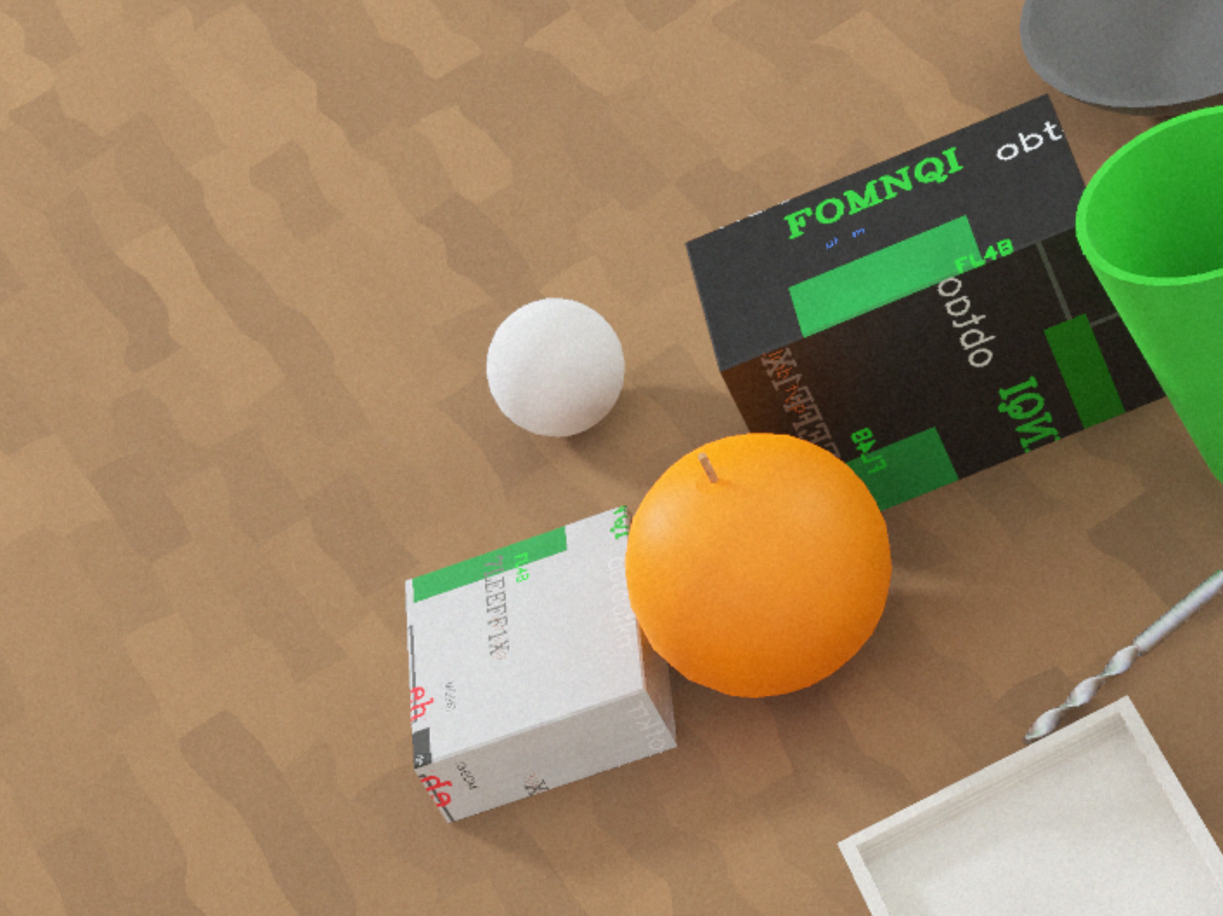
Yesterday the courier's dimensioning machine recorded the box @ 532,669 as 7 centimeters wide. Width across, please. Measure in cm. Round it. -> 7 centimeters
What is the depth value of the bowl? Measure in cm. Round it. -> 125 centimeters
